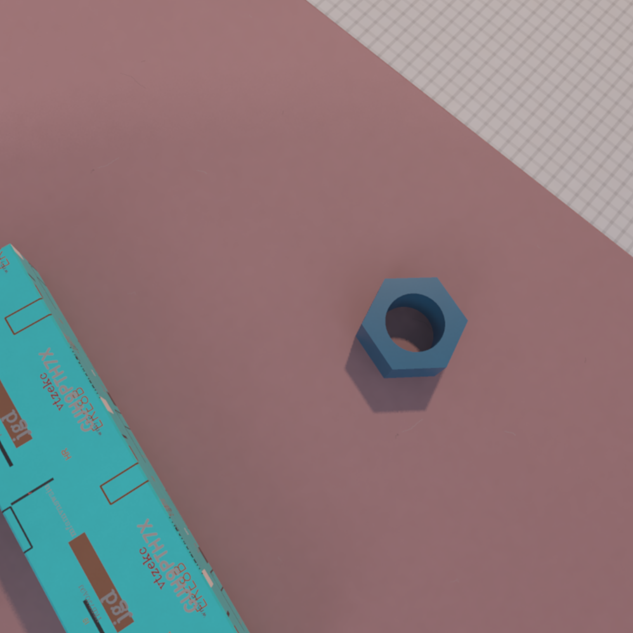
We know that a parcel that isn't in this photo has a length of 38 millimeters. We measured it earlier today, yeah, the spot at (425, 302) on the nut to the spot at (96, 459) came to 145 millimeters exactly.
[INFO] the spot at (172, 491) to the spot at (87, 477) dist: 43 millimeters.
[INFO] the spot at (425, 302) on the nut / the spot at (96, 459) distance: 145 millimeters.
